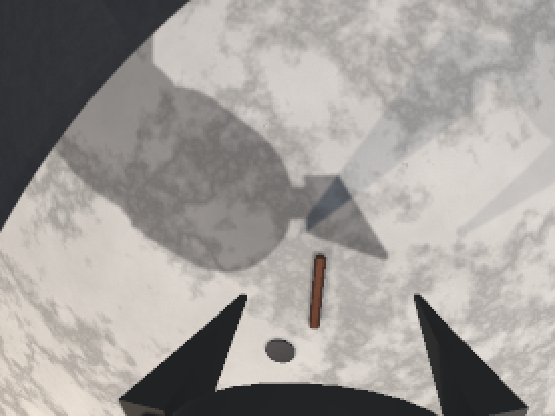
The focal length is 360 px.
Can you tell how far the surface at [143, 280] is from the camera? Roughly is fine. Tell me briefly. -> Estimated at 24 centimetres.
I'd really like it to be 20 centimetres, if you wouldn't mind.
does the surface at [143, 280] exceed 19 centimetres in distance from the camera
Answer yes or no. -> yes
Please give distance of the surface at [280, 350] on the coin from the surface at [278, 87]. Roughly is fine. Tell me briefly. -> Roughly 17 centimetres in a straight line.
